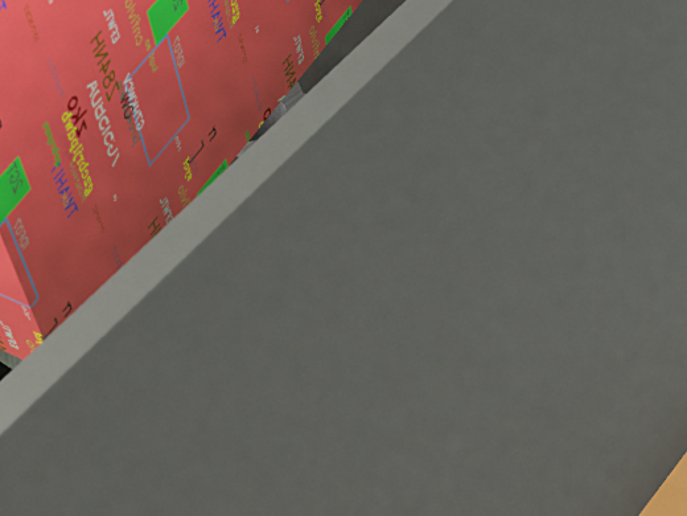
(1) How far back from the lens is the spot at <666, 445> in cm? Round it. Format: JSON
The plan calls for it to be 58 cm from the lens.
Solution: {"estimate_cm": 44}
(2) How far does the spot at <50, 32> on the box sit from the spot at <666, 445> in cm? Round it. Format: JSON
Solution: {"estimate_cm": 19}
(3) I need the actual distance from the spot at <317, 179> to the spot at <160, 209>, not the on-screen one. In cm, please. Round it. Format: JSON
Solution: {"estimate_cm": 11}
